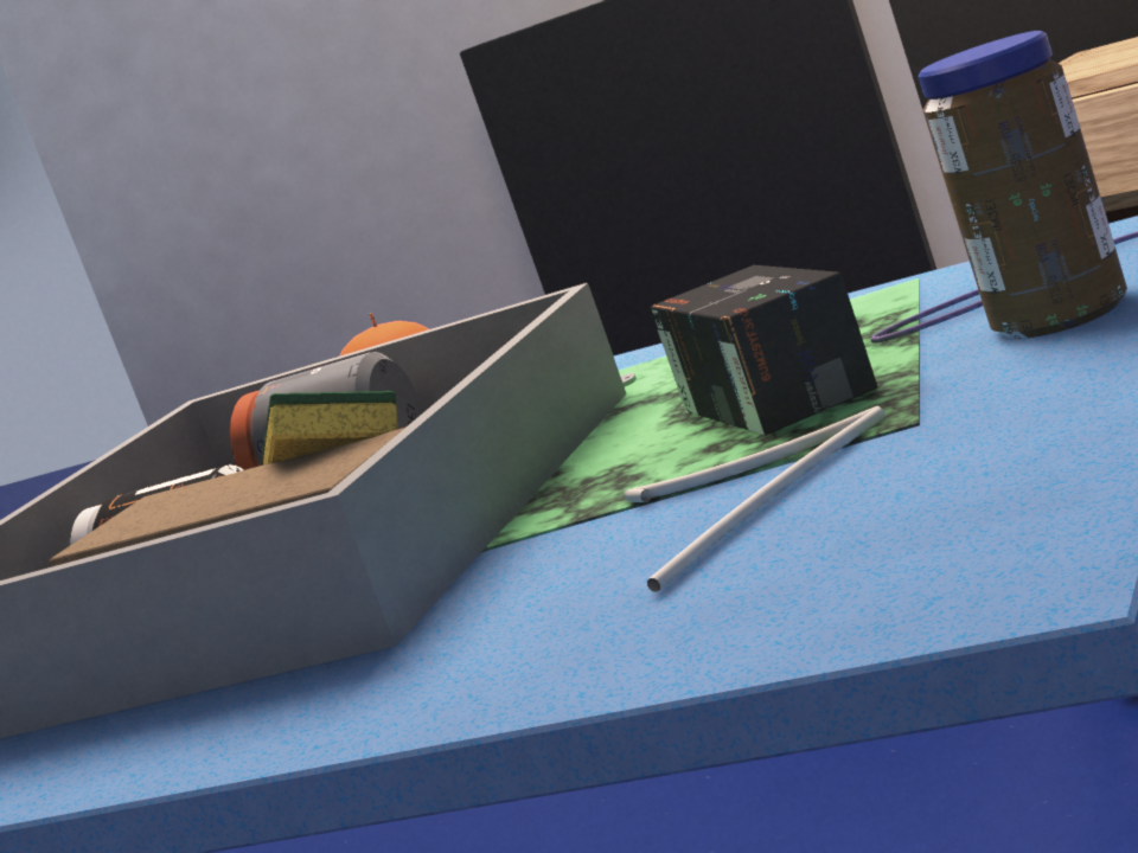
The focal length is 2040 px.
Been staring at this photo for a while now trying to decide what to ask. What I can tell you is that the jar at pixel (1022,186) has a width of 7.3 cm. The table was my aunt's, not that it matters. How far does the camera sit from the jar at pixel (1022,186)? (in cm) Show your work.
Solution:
True span = 7.3 cm, as given
Endpoints: (953, 209), (1091, 166)
Span in pixels = √((1091 − 953)² + (209 − 166)²) = 145 px
Distance from the camera = focal length × true span ÷ span in pixels = 2040 × 7.3 ÷ 145 = 102.7 cm
